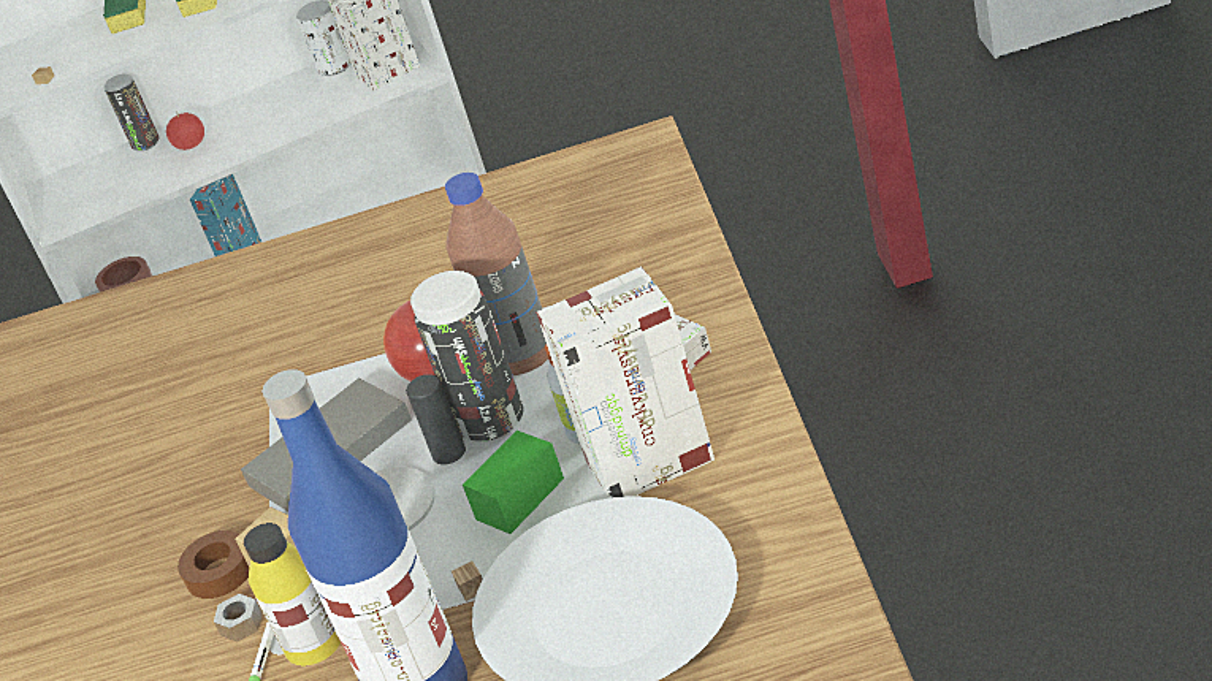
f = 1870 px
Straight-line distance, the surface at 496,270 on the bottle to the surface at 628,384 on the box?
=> 21cm
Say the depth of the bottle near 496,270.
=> 160cm
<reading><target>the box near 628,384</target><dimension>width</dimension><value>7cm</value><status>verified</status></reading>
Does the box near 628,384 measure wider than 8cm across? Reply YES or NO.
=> NO
